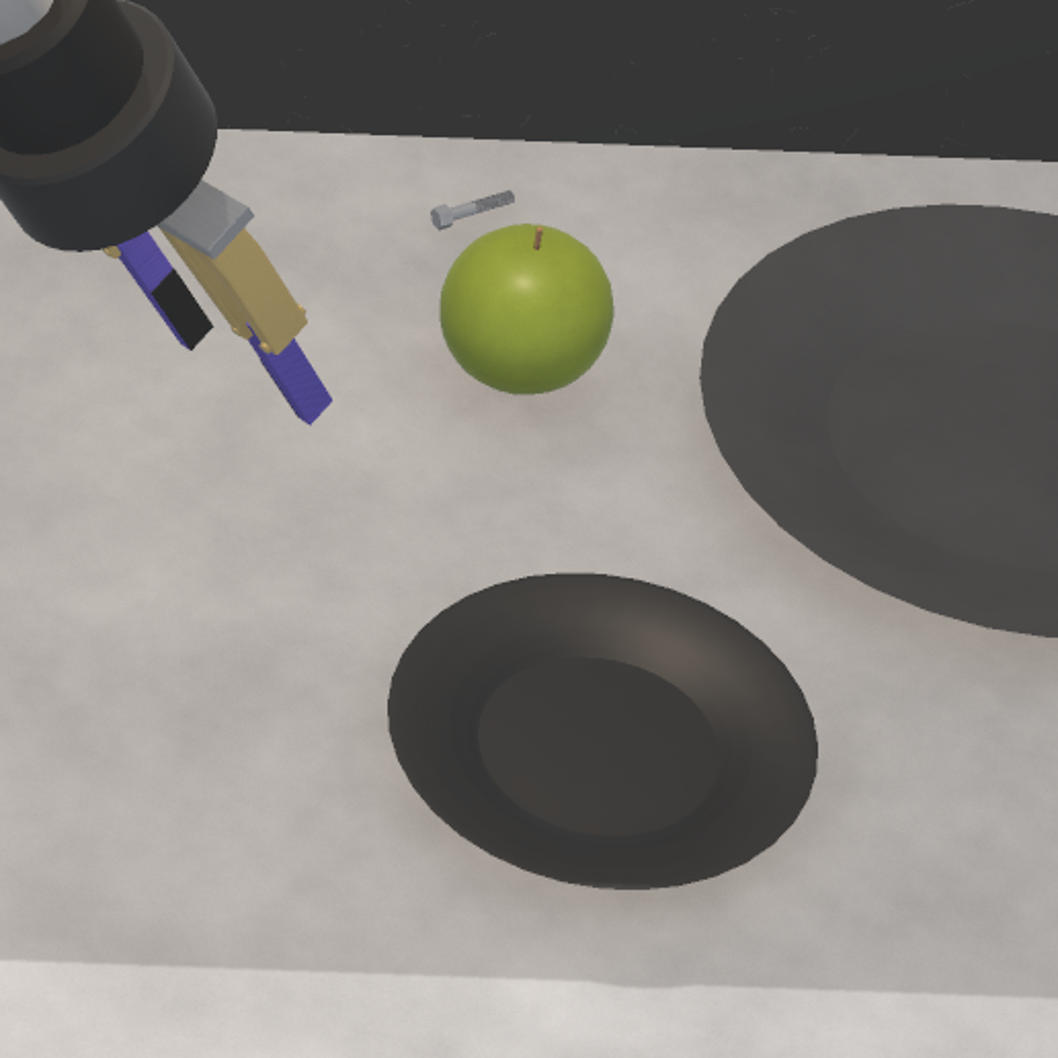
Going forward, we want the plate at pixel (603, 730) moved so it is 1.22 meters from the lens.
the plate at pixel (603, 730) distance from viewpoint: 1.41 meters
